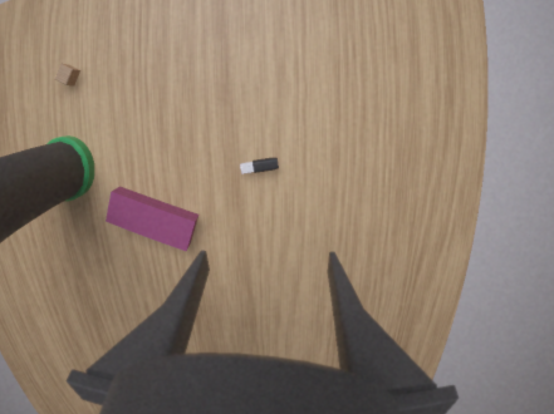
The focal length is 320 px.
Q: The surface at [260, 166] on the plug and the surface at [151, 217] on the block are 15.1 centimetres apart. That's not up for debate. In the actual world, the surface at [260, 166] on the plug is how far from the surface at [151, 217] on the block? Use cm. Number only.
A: 15.1
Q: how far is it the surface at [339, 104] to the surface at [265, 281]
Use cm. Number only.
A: 25.9
